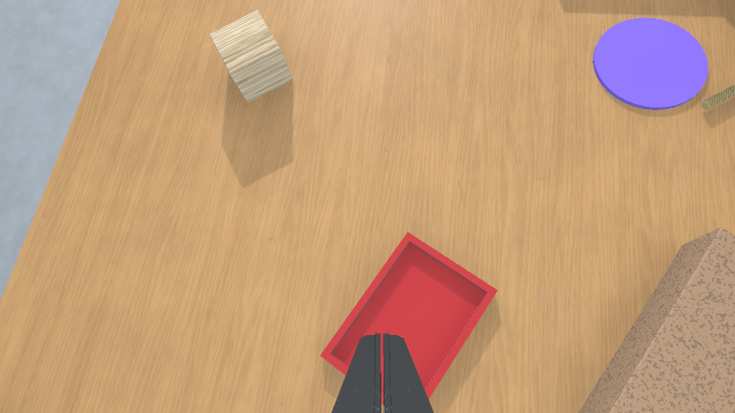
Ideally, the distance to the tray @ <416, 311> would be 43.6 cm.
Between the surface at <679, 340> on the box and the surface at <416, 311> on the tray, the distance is 17.2 cm.
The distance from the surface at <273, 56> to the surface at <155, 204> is 16.8 cm.
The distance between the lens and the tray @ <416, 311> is 36 cm.
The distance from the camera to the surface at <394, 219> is 38.9 cm.
